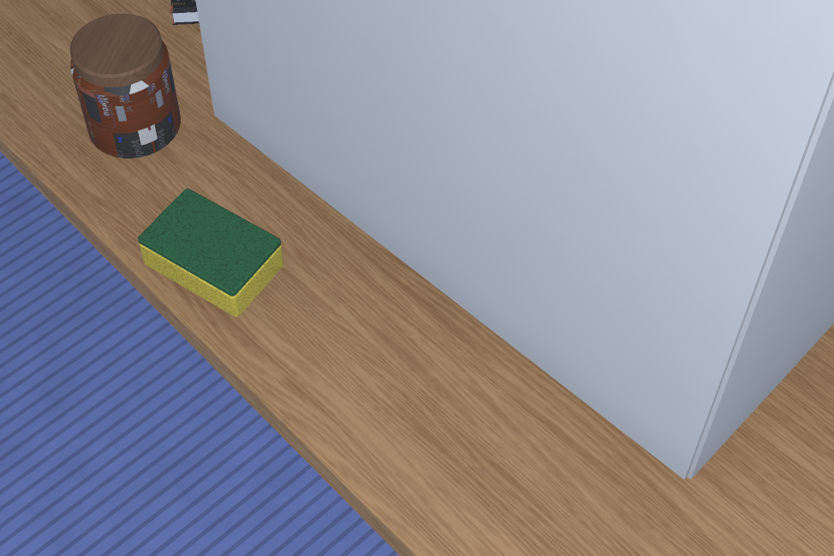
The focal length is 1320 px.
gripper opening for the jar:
7.8cm.
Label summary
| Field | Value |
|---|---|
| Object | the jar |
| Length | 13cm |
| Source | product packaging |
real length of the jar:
13cm.
